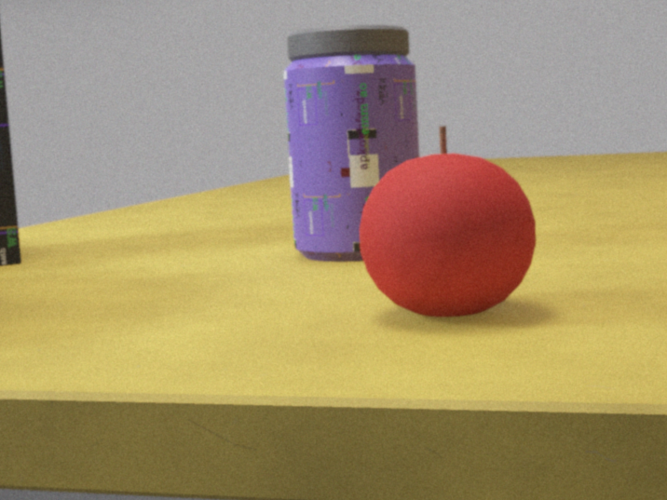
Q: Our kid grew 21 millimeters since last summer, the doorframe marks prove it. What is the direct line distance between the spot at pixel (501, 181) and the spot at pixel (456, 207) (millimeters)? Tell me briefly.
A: Going straight from the spot at pixel (501, 181) to the spot at pixel (456, 207) covers 22 millimeters.
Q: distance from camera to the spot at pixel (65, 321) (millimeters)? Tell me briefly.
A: The depth of the spot at pixel (65, 321) is 391 millimeters.
